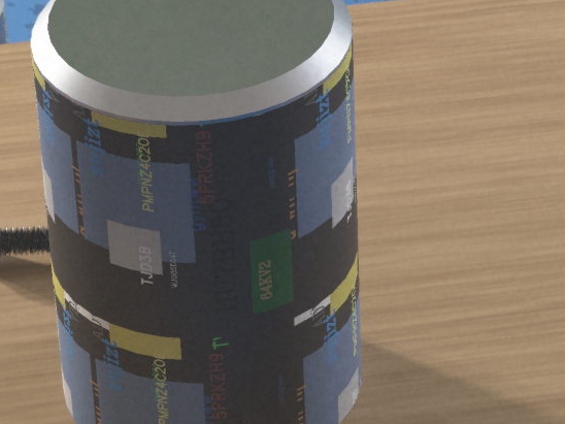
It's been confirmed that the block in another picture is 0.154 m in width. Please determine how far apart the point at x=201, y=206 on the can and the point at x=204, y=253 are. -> 0.013 m
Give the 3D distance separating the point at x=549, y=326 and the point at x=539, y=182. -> 0.064 m
